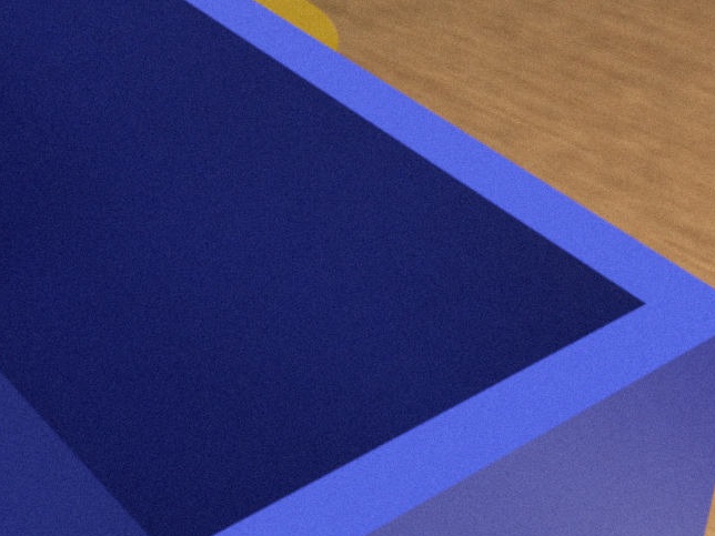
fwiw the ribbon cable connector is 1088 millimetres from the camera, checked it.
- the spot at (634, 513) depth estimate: 211 millimetres
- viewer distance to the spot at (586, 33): 2585 millimetres
